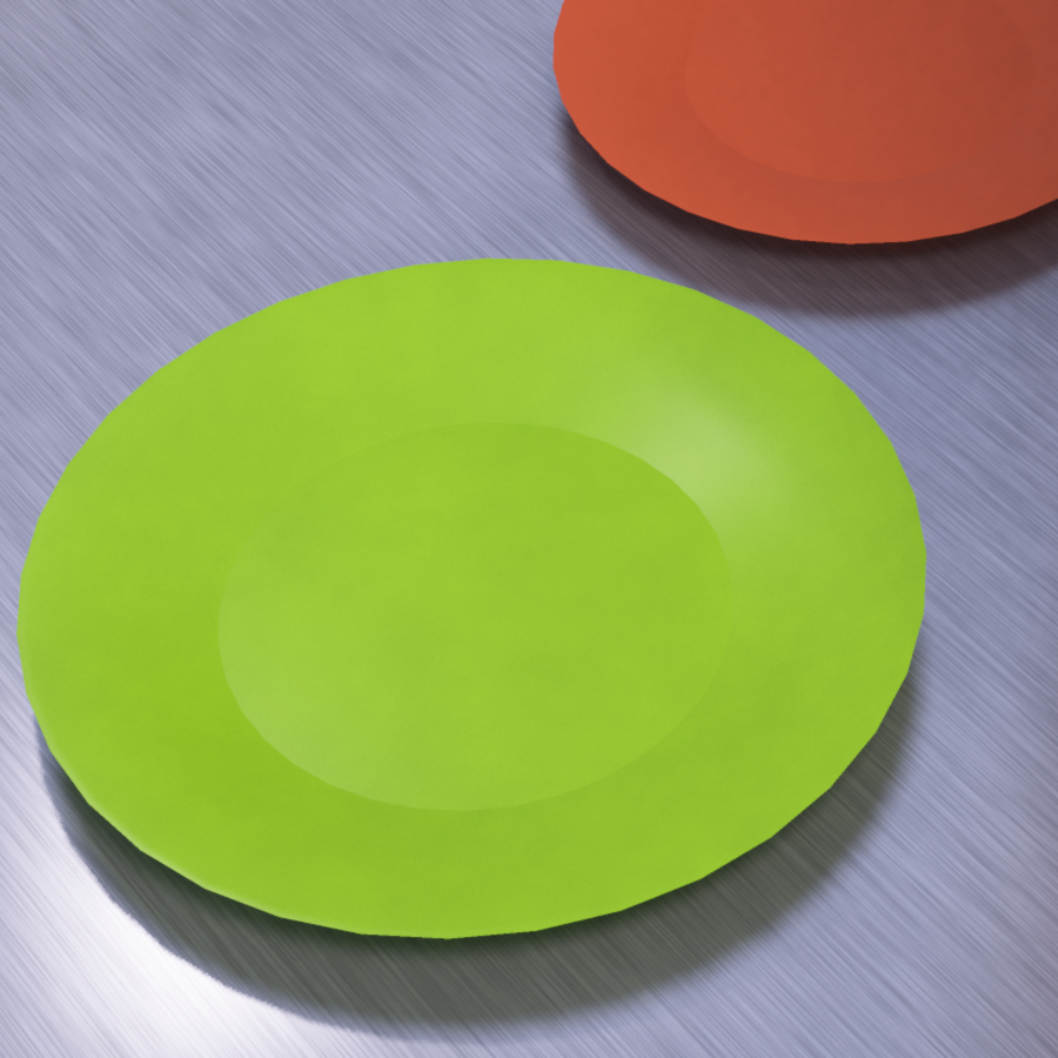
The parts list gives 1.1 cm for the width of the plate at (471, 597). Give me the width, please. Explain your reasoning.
1.1 cm can't be right, so I'll go by the picture.
Distance ≈ 86.1 cm
Edges: (18, 639), (925, 556)
Span in the image = √((925 − 18)² + (639 − 556)²) = 911 px
Focal length ≈ 3080 px
Physical span = distance × span in the image ÷ focal length = 86.1 × 911 ÷ 3080 = 25.5 cm
